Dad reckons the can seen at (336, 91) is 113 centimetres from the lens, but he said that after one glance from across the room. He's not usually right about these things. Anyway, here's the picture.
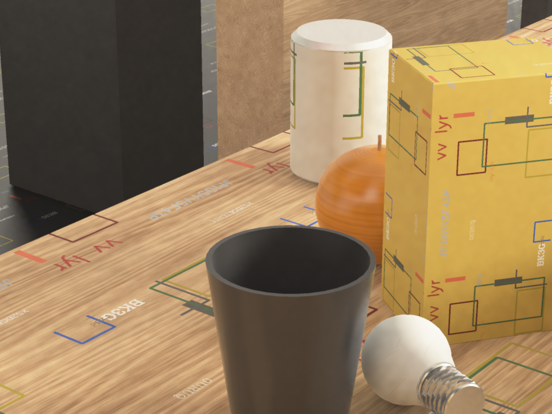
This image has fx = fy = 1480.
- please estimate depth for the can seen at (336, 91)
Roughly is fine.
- 106 centimetres
